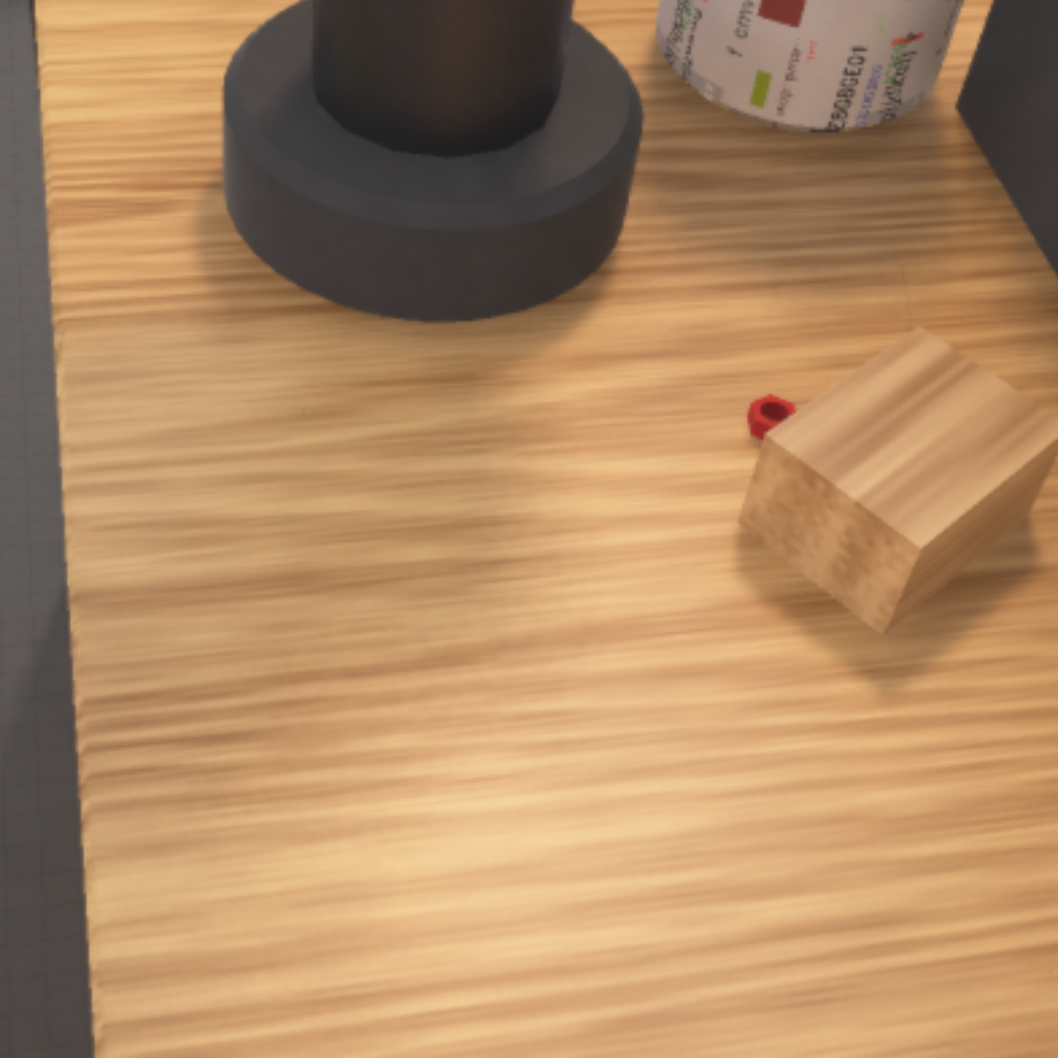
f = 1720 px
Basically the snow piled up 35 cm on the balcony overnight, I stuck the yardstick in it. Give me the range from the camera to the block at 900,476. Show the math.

Real span ≈ 4.8 cm
Edge pixels: (811, 402), (992, 543)
Apparent span = √((992 − 811)² + (543 − 402)²) = 229 px
Depth = focal length × real span ÷ apparent span = 1720 × 4.8 ÷ 229 = 36.1 cm
